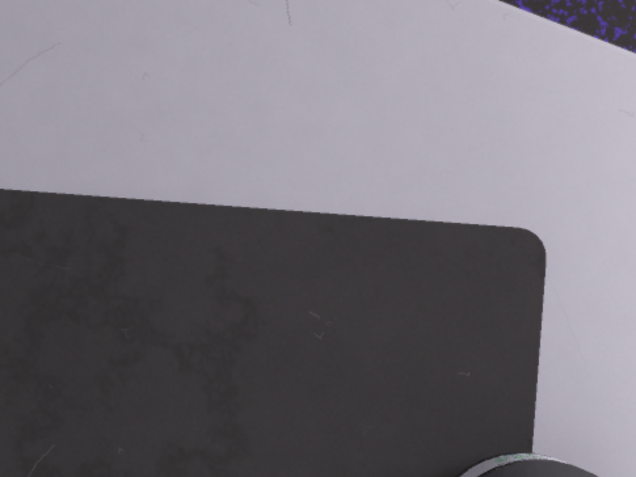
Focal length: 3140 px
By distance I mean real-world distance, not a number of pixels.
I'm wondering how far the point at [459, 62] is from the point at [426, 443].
Somewhere around 0.15 m.
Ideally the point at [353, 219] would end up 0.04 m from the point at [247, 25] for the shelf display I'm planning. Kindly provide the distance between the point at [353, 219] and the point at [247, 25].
About 0.09 m, straight-line.
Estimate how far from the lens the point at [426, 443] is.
Roughly 1.23 m from the viewpoint.
